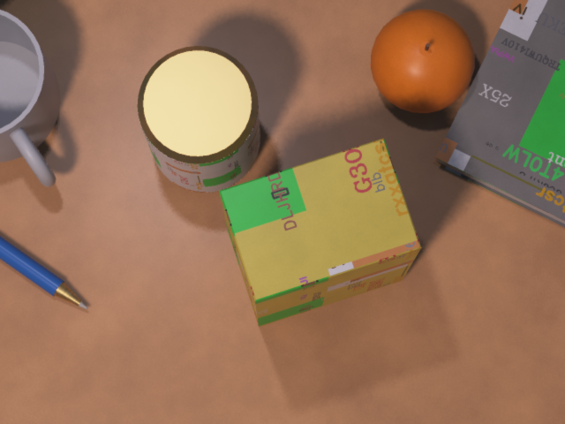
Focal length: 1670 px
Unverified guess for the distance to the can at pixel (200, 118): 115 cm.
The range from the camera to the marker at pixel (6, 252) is 110 cm.
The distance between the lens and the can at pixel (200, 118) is 101 cm.
